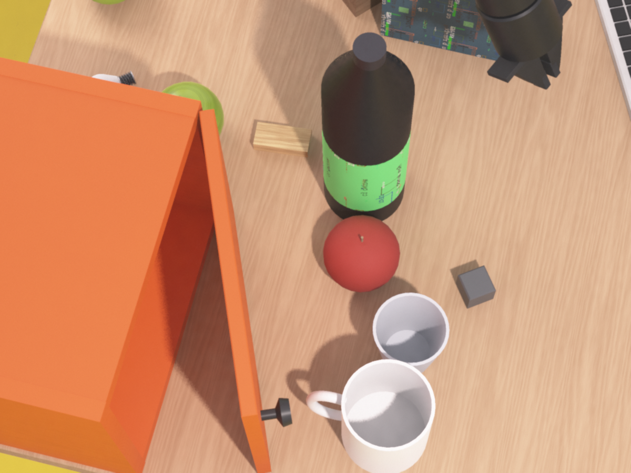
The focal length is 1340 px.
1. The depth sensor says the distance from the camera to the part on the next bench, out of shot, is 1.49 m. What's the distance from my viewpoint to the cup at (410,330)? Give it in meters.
1.41
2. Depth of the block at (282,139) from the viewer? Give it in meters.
1.48
